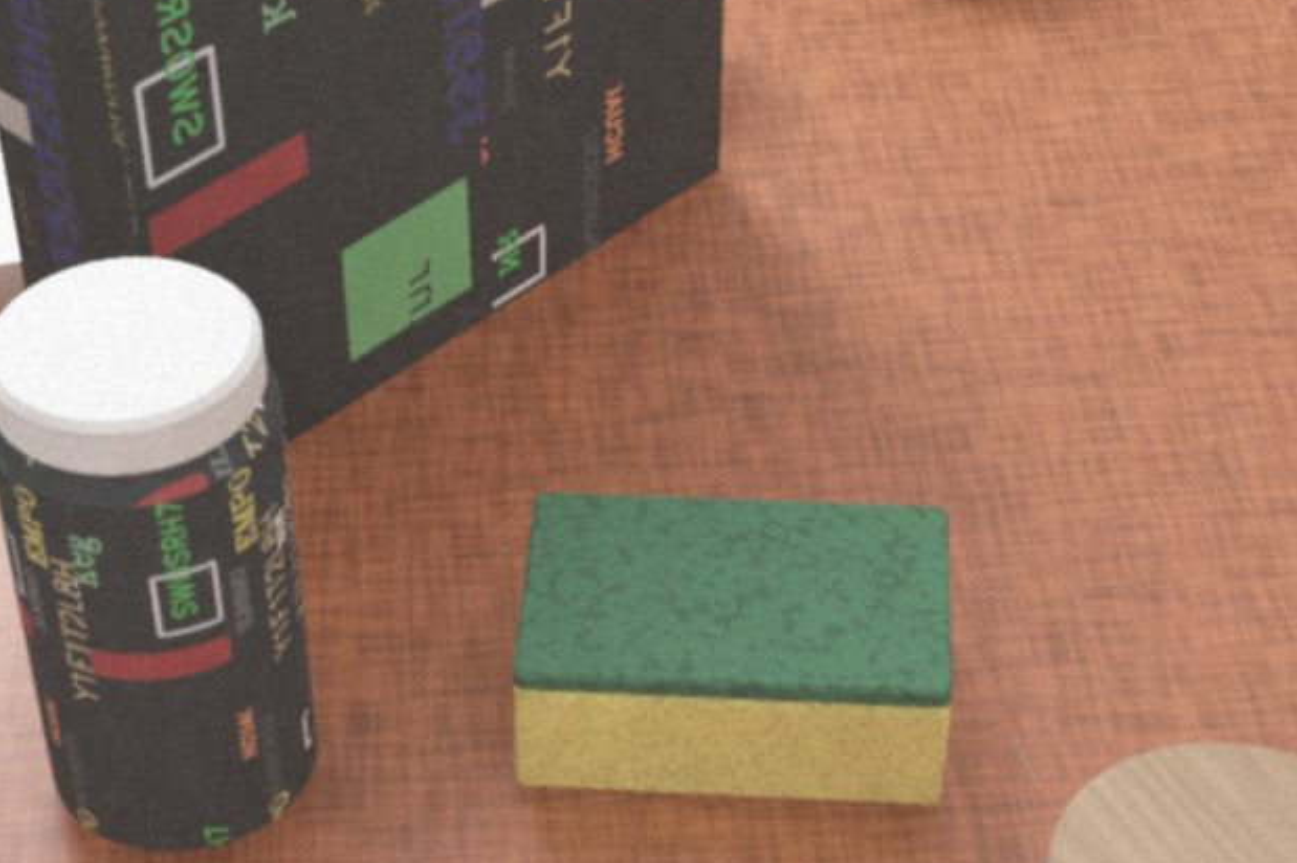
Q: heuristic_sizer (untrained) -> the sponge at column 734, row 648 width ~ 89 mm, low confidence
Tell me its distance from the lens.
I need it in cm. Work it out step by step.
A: Actual span ≈ 10.1 cm
Edges: (517, 639), (950, 655)
Apparent span = √((950 − 517)² + (655 − 639)²) = 433 px
Focal length ≈ 2870 px
Depth = focal length × actual span ÷ apparent span = 2870 × 10.1 ÷ 433 = 66.9 cm
